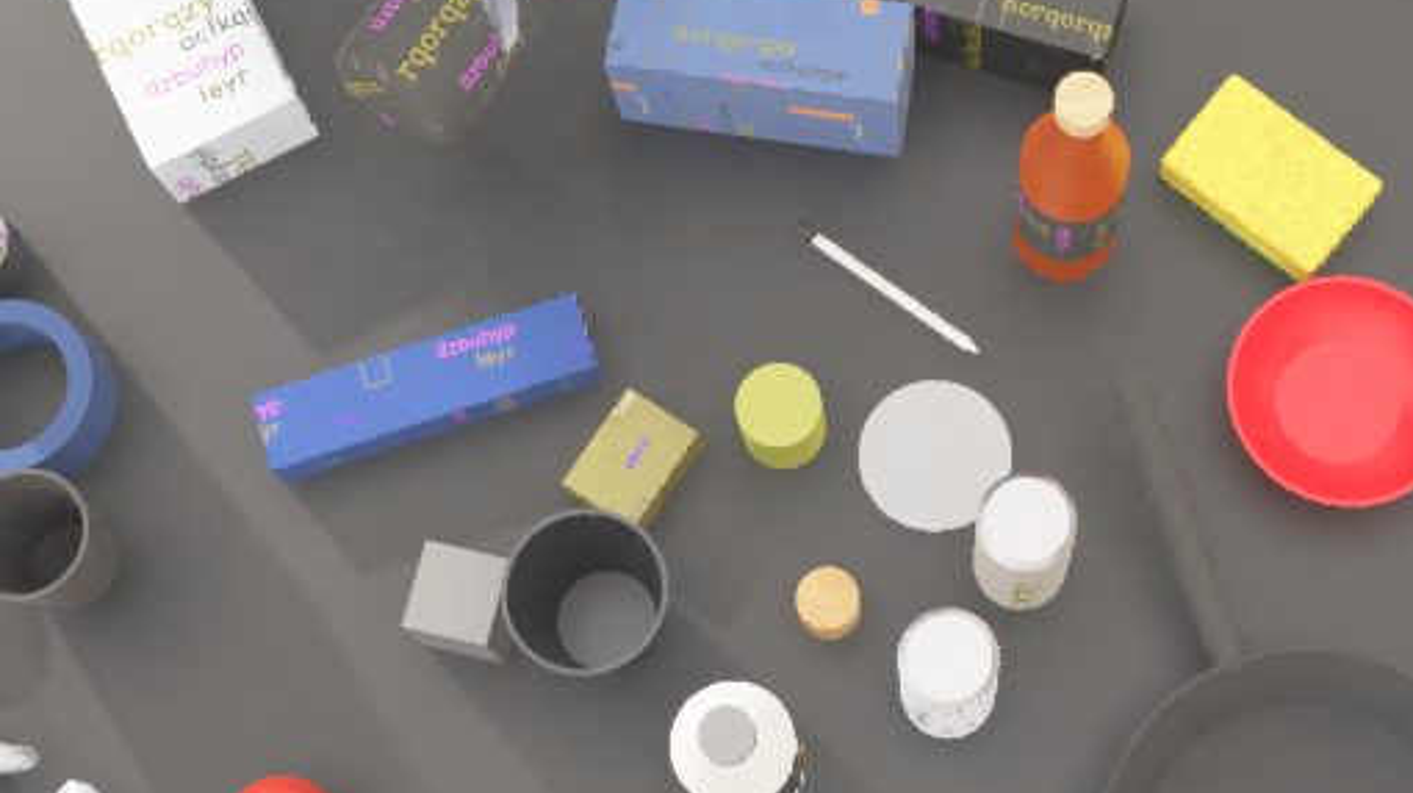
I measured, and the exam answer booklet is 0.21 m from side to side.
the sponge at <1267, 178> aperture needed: 0.08 m
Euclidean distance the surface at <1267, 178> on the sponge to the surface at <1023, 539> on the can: 0.29 m
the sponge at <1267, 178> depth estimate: 1.55 m
